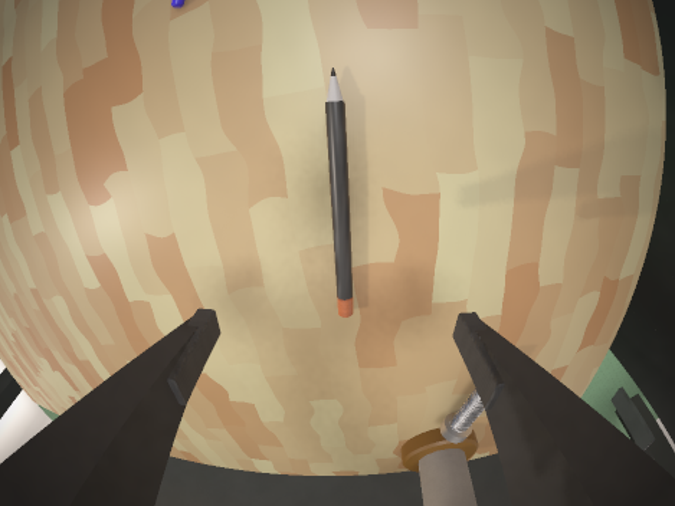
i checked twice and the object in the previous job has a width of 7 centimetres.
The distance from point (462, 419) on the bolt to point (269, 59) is 30 centimetres.
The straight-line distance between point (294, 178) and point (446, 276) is 11 centimetres.
